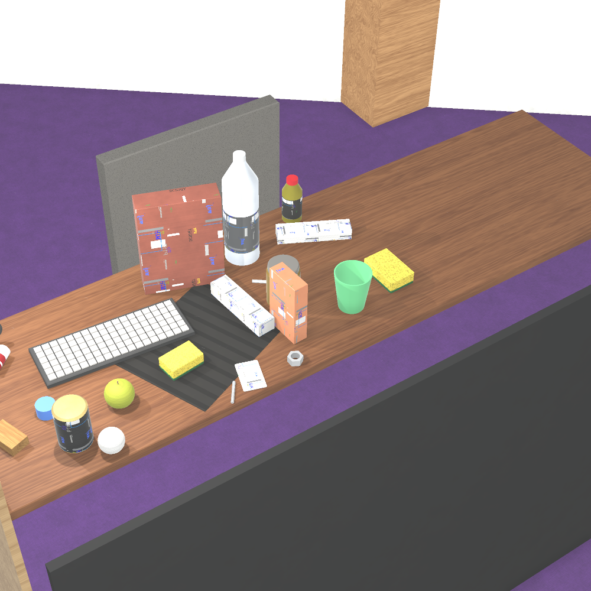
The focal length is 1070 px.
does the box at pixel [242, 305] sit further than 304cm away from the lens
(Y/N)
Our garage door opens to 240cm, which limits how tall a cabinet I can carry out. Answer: N.
